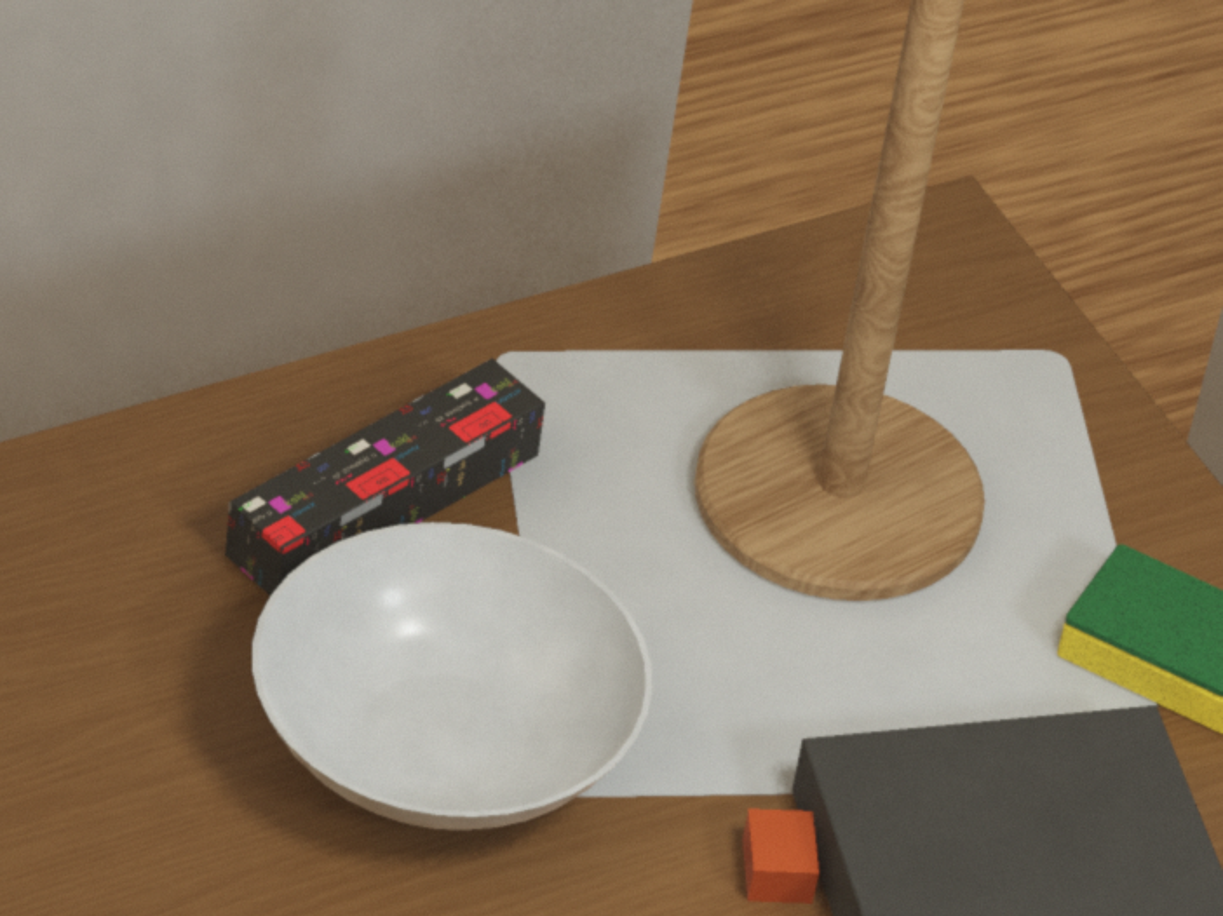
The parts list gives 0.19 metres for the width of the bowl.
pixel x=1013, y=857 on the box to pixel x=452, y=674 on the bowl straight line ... 0.29 metres
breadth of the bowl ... 0.19 metres
